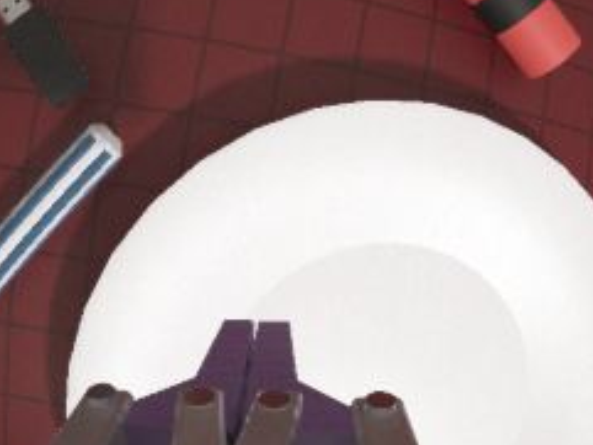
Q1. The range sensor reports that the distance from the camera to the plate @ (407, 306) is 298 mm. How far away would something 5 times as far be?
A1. 1490 mm.

